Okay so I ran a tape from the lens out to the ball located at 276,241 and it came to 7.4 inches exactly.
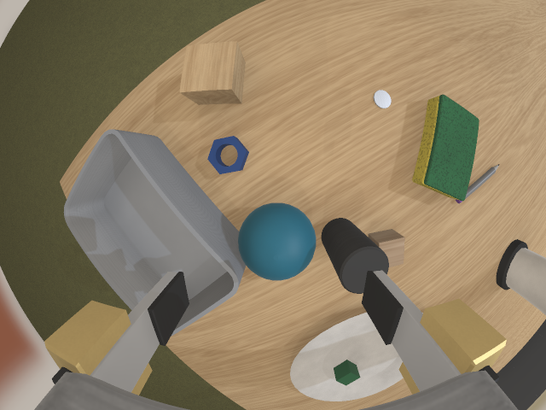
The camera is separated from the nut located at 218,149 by 9.4 inches.
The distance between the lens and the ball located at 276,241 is 7.4 inches.
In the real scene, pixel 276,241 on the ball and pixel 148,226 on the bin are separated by 7.7 inches, point to point.
